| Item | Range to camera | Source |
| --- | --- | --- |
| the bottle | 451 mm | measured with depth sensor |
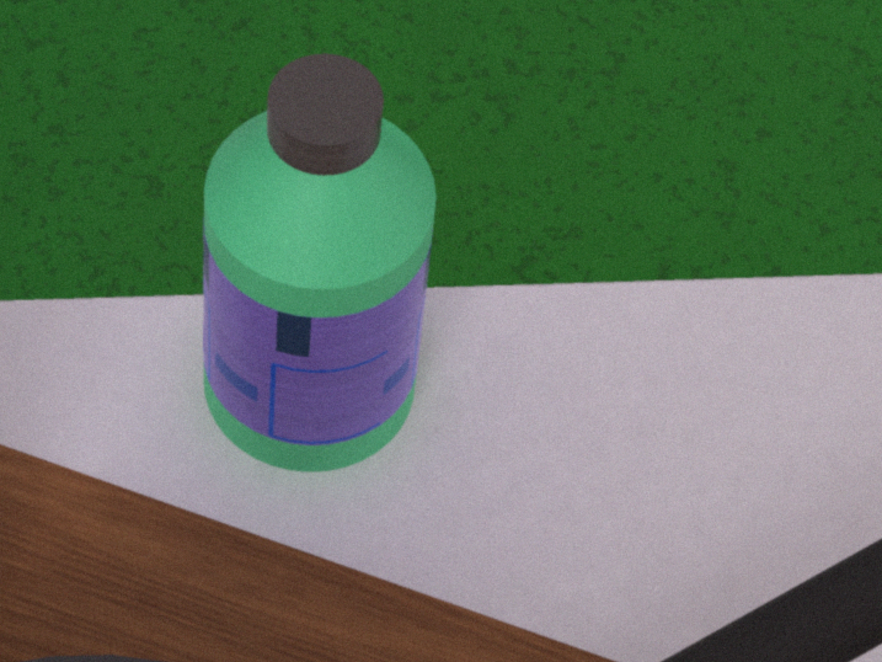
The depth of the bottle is 451 mm.
